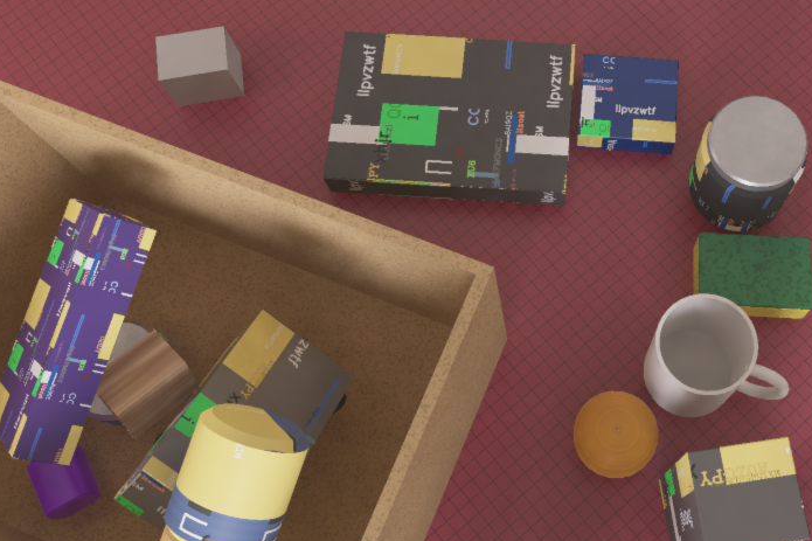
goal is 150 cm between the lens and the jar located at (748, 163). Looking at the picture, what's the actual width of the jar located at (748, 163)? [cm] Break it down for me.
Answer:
Depth ≈ 85.3 cm
Edges: (701, 140), (793, 186)
Size in the image = sqrt((793 - 701)^2 + (186 - 140)^2) = 103 px
Focal length ≈ 1040 px
Physical size = depth * size in the image / focal length = 85.3 * 103 / 1040 = 8.4 cm
